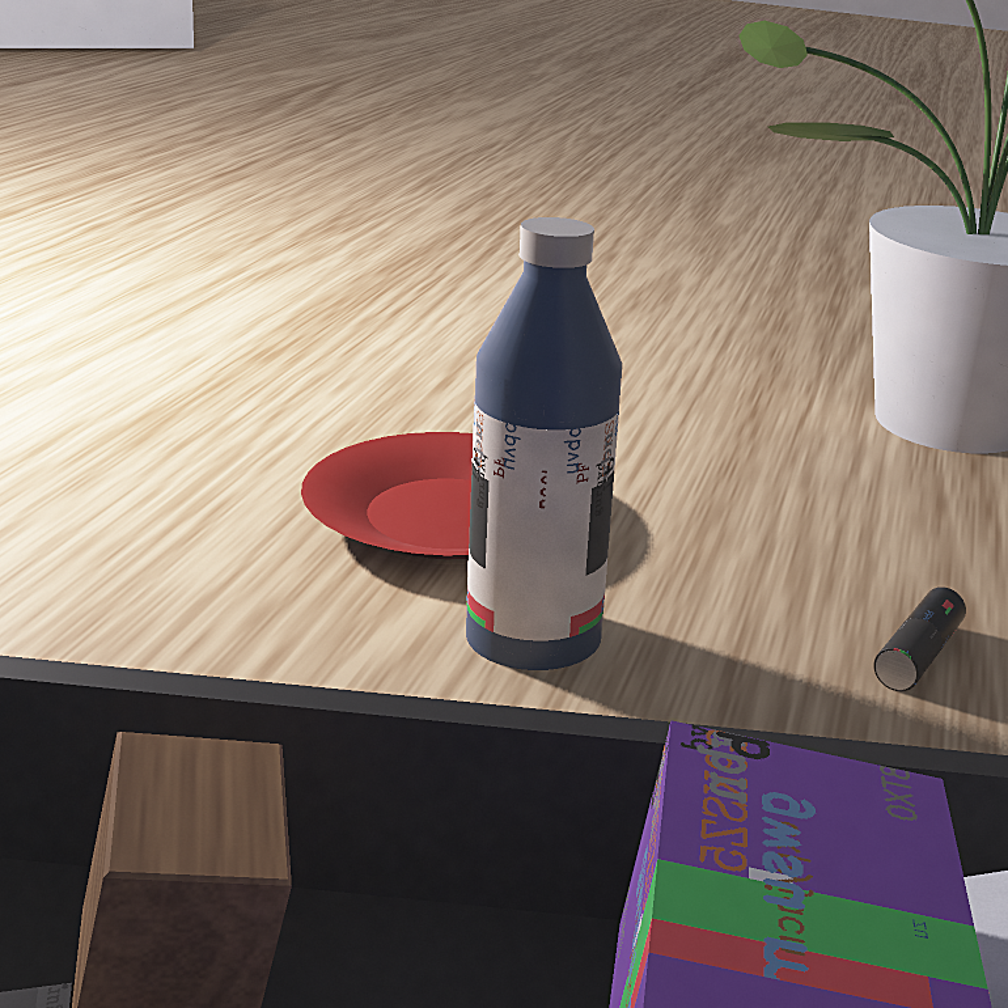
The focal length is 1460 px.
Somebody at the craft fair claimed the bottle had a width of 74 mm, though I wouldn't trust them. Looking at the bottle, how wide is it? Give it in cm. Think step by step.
Depth ≈ 61.6 cm
Edges: (472, 440), (616, 447)
Apparent size = sqrt((616 - 472)^2 + (447 - 440)^2) = 144 px
Actual size = depth * apparent size / focal length = 61.6 * 144 / 1460 = 6.1 cm
